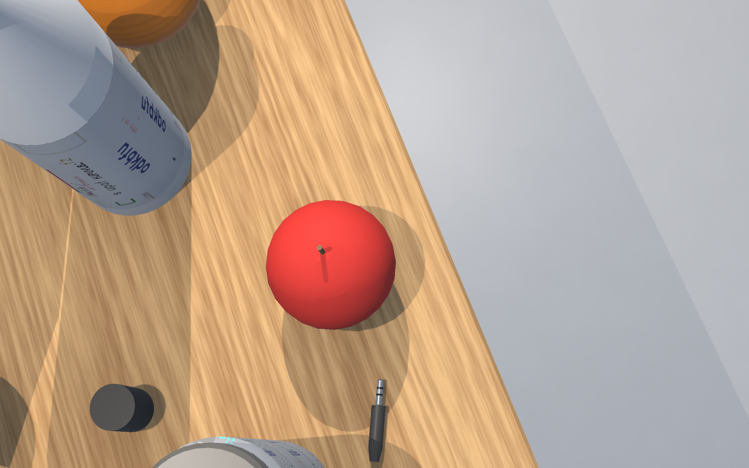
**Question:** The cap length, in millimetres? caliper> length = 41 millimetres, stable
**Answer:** 41 millimetres

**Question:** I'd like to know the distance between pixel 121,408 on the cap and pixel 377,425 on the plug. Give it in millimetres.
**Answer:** 157 millimetres

